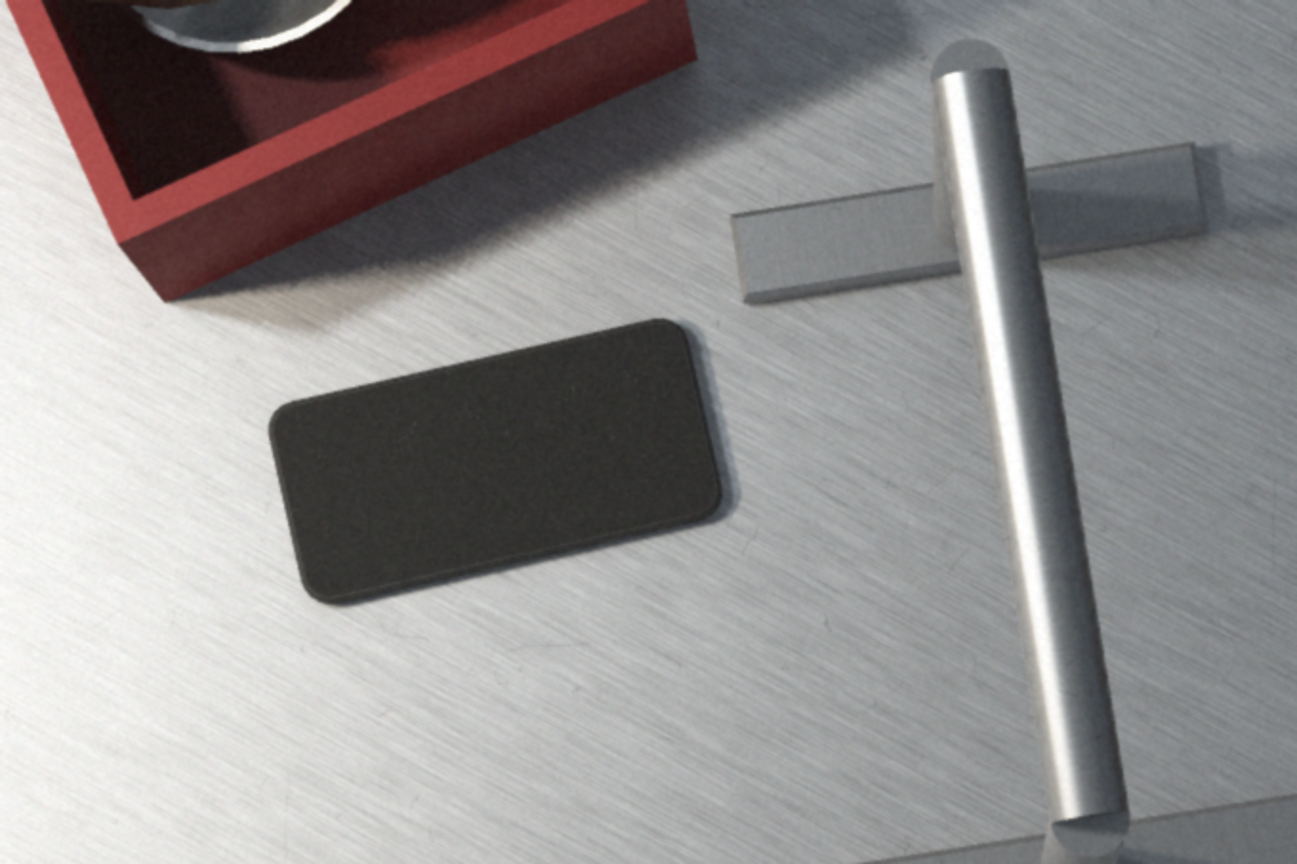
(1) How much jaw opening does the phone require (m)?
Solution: 0.07 m or so.
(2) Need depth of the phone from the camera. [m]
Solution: I'd say 2.1 m.
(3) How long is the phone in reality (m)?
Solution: around 0.15 m
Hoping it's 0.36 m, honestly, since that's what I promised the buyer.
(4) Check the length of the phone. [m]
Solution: I make the phone about 0.15 m.
